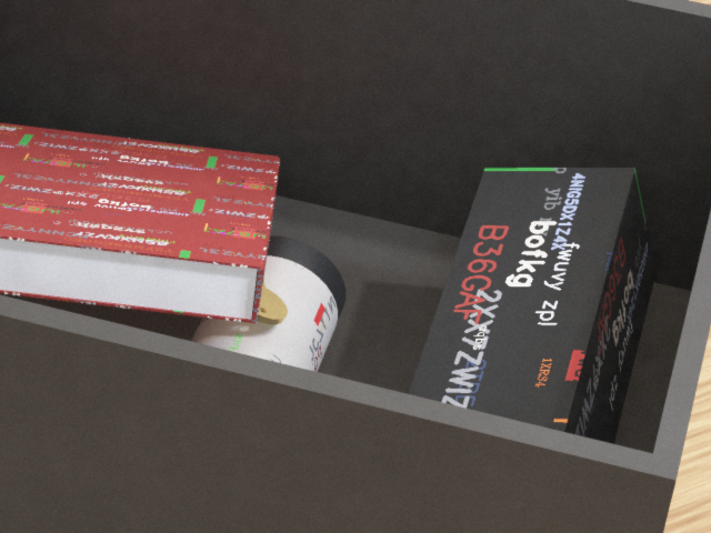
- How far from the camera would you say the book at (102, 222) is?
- 92.1cm
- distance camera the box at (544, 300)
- 96.1cm
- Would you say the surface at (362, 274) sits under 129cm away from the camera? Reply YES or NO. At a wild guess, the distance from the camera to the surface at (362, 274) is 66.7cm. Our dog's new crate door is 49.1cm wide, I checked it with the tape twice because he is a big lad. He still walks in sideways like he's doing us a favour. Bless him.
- YES
